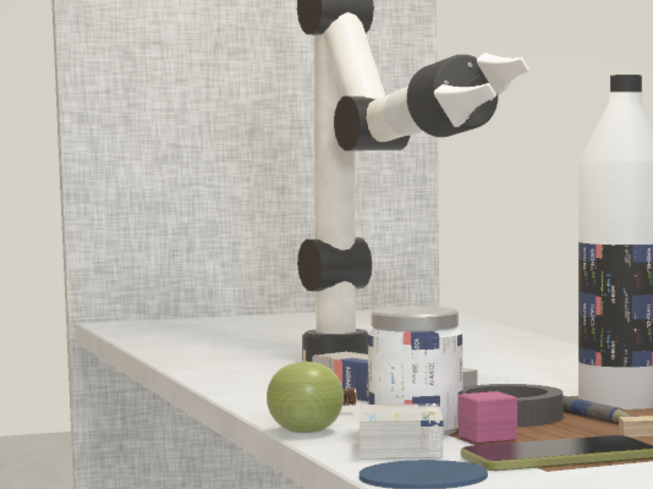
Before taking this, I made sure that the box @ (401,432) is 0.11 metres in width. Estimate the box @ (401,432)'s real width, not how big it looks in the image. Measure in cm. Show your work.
True size = 11.0 cm (given)
There's nothing to calculate: the width is 11.0 cm.
